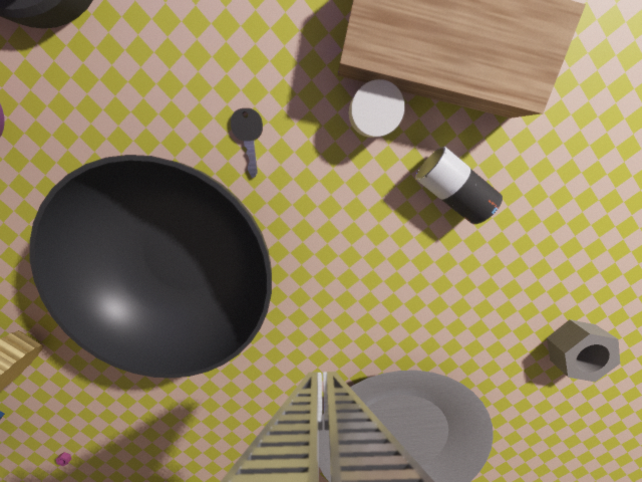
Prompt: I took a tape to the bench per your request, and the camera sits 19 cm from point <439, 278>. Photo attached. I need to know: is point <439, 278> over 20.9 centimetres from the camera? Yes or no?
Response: no

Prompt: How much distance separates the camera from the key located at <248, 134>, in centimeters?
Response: 16.4 centimetres

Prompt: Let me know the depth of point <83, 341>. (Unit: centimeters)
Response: 16.1 centimetres

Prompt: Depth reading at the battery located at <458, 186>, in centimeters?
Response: 15.4 centimetres

